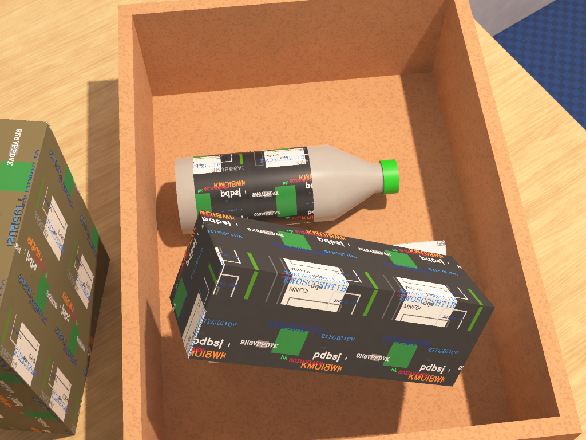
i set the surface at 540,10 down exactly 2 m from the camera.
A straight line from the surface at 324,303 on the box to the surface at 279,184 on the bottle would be 0.2 m long.
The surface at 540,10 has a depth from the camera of 2 m.
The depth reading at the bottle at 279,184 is 0.69 m.
